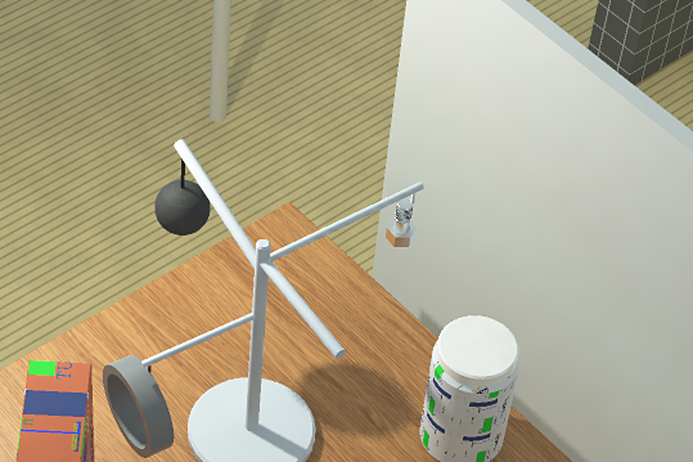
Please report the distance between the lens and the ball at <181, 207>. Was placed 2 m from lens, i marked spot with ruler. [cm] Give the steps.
Depth = 200.0 cm (your figure)
No estimate is needed, so the answer is 200.0 cm.
